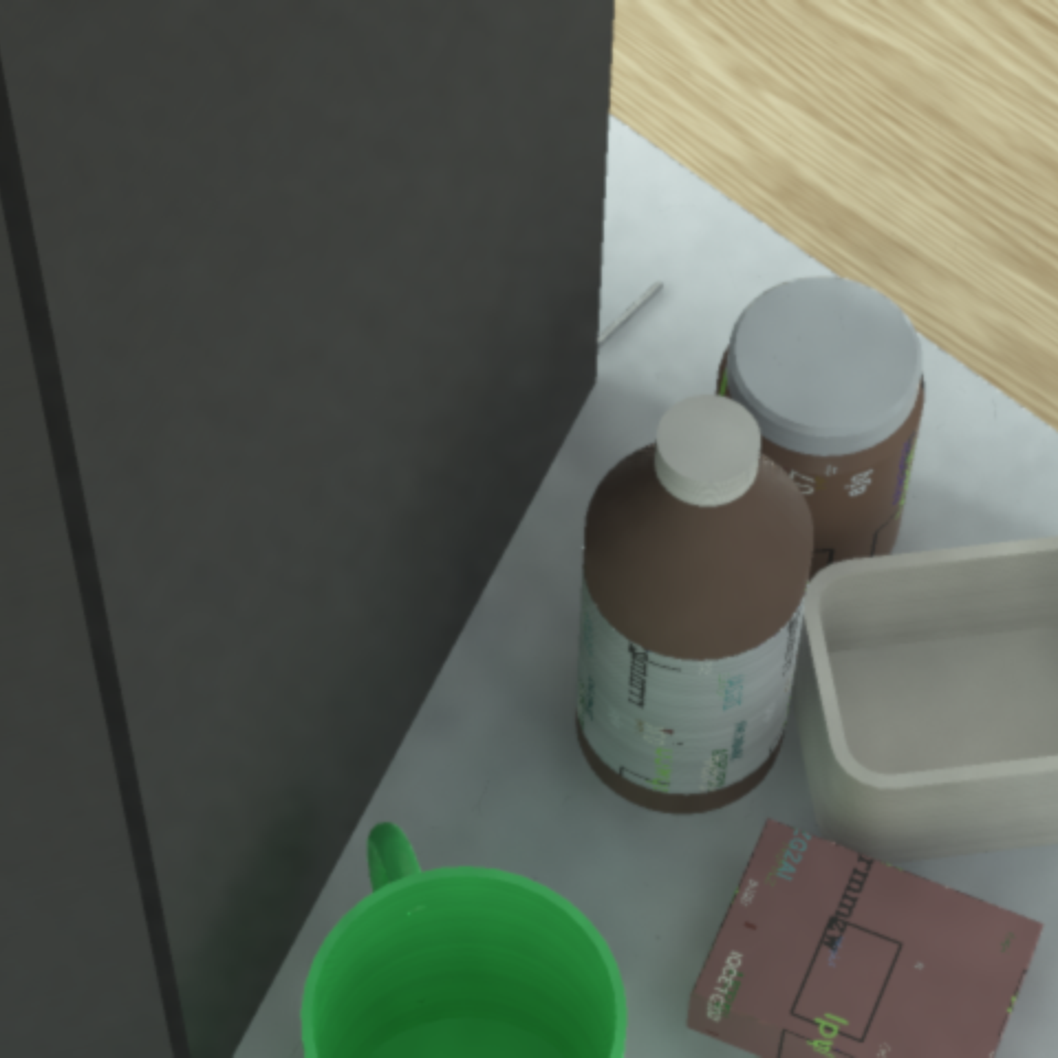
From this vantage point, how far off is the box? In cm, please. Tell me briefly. 107 centimeters.
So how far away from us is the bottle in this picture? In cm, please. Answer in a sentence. That's 101.9 centimeters.
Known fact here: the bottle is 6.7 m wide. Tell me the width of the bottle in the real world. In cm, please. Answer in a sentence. 6.7 m can't be right. It looks like about 6.7 centimeters.
